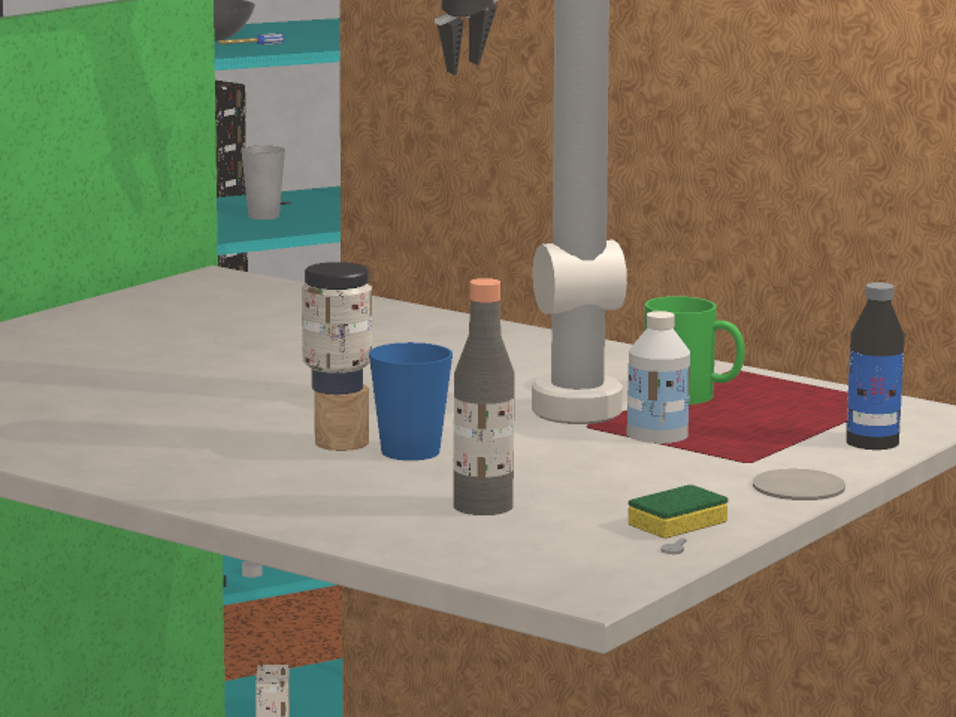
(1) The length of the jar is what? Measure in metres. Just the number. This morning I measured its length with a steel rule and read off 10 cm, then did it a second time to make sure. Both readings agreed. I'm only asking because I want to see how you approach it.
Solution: 0.1
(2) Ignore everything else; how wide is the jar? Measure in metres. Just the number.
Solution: 0.06
